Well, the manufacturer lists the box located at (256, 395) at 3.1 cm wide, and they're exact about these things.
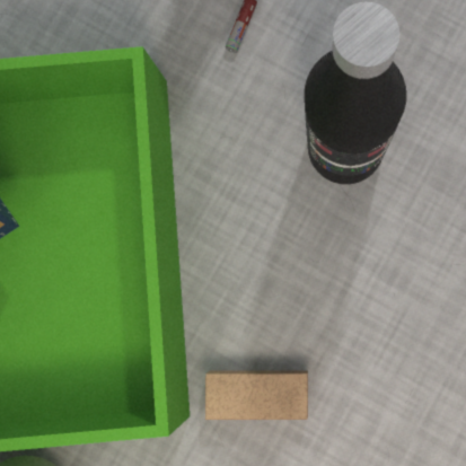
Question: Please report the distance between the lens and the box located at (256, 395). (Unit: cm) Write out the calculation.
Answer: True span ≈ 3.1 cm, as given
Edge pixels: (256, 370), (256, 419)
Span in pixels = 419 - 370 = 49 px
Focal length ≈ 690 px
Depth = focal length * true span / span in pixels = 690 * 3.1 / 49 = 43.7 cm
